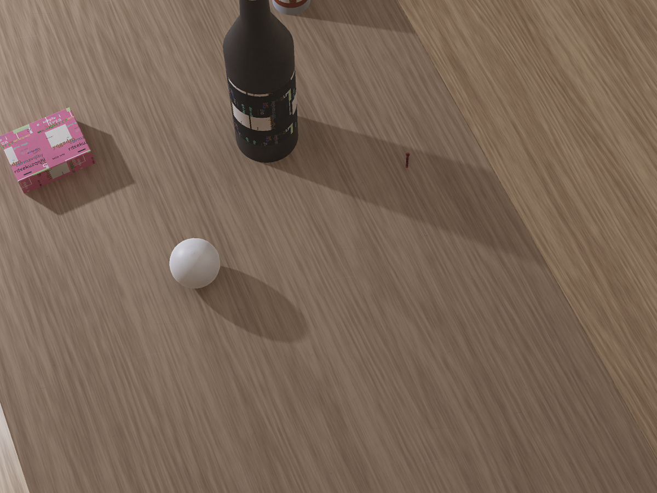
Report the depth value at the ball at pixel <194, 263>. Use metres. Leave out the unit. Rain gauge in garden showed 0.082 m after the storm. 1.27
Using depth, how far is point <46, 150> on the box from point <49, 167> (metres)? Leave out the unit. 0.02
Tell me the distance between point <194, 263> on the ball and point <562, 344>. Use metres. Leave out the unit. 0.42
